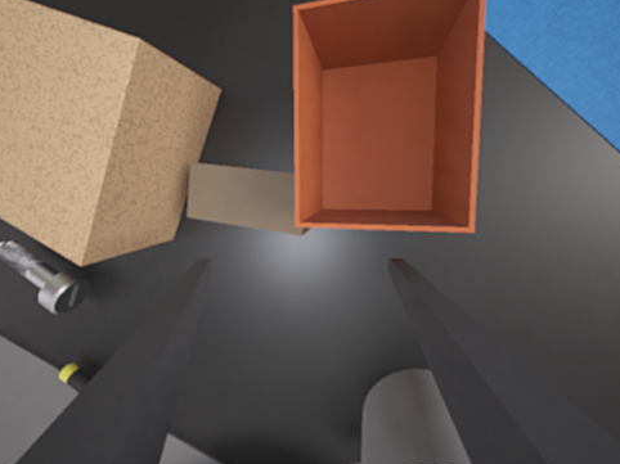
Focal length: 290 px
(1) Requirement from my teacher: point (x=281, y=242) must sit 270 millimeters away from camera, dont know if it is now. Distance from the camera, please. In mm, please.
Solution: 230 millimeters.
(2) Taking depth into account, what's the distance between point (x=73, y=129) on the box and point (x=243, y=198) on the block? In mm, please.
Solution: 105 millimeters.
